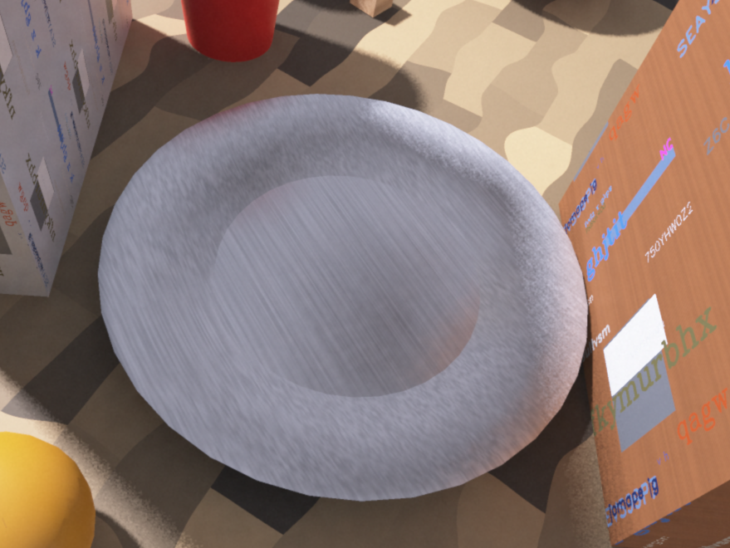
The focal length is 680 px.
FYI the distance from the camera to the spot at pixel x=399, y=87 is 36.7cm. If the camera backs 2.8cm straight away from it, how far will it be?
39.5cm

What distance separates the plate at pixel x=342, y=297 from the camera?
27.8cm

